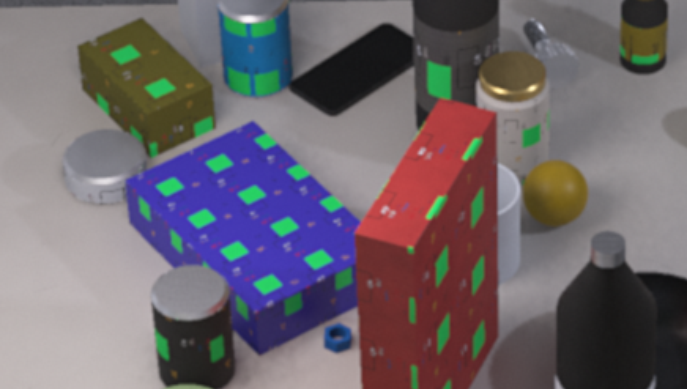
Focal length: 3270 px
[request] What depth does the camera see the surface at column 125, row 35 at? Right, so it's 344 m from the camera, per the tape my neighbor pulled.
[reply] That 344 m doesn't fit this picture. I'd estimate 344cm.
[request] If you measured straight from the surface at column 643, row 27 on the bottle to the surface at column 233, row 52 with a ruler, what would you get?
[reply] 43cm
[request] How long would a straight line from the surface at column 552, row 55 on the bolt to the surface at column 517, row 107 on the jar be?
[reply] 18cm
